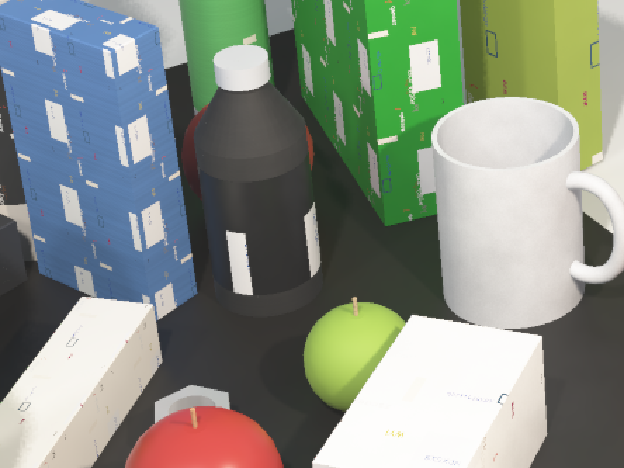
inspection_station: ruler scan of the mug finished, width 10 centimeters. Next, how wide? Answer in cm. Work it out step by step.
Actual size ~ 10.0 cm (given)
Answer: 10.0 cm
